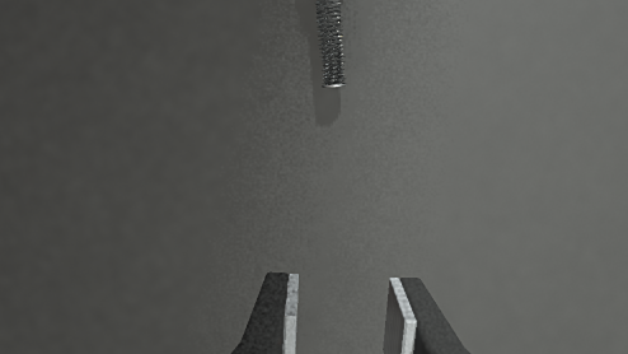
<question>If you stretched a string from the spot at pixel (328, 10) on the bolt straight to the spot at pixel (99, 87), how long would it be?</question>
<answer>approx. 76 mm</answer>
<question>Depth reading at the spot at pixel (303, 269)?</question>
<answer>approx. 165 mm</answer>
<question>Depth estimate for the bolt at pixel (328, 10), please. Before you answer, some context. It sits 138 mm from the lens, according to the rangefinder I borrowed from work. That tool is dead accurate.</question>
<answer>138 mm</answer>
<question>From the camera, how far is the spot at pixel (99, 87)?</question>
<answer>approx. 151 mm</answer>
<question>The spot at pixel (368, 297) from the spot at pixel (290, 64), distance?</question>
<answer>approx. 85 mm</answer>
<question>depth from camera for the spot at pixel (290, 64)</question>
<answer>approx. 150 mm</answer>
